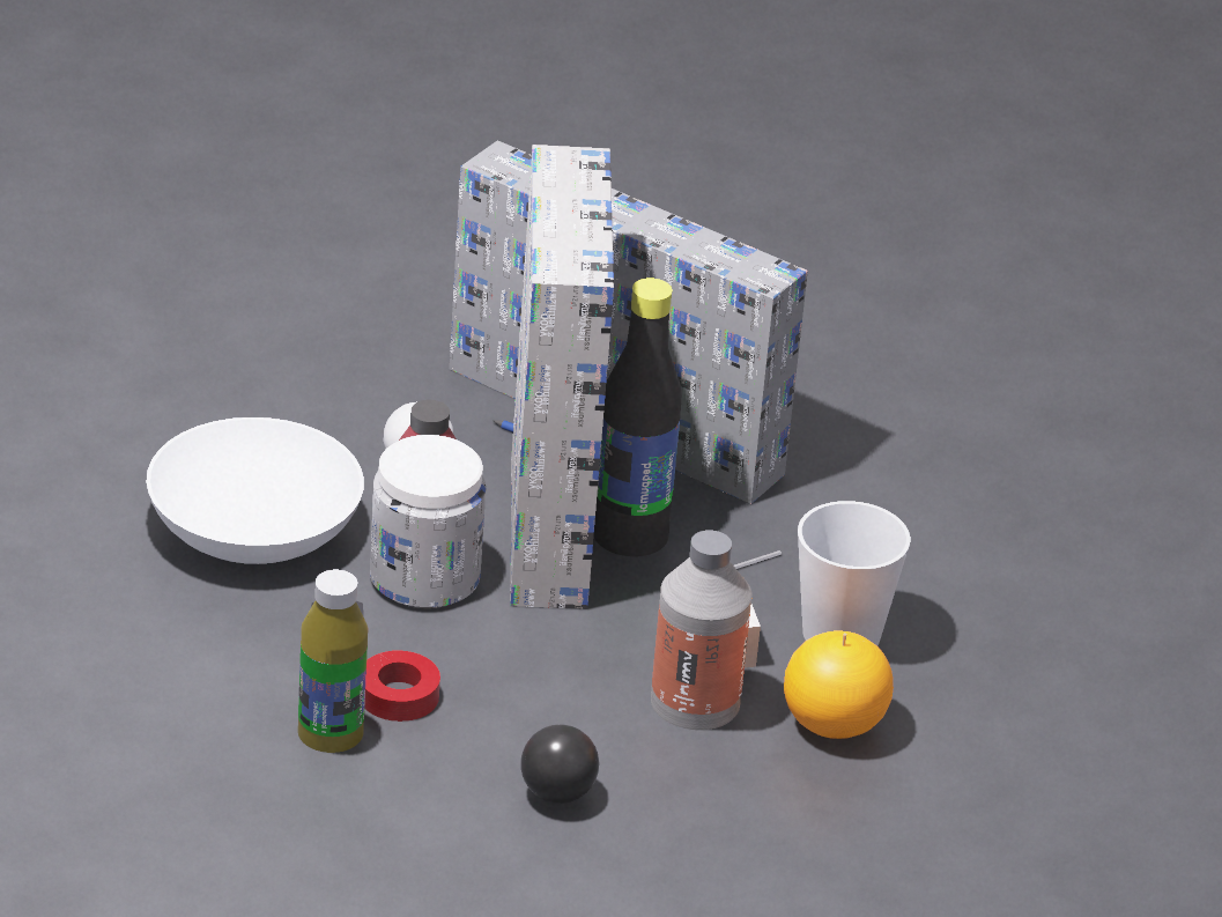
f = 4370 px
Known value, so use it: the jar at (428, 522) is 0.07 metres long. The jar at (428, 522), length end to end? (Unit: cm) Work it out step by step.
True size ~ 7.0 cm (your figure)
There's nothing to calculate: the length is 7.0 cm.
